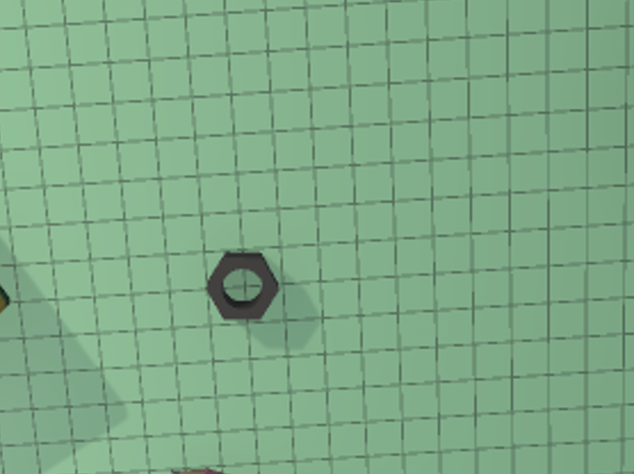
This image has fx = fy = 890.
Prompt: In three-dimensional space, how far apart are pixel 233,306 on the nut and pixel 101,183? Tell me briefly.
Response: About 2.9 in.

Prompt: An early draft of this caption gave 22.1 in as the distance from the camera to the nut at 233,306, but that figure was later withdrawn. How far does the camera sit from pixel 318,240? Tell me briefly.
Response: It's roughly 14.4 in from the lens.

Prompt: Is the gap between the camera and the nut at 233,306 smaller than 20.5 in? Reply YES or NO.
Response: YES

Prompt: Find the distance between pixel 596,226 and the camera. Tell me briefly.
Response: Its depth is about 14.7 in.

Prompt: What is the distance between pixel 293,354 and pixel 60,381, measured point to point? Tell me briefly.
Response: It's about 3.9 in.

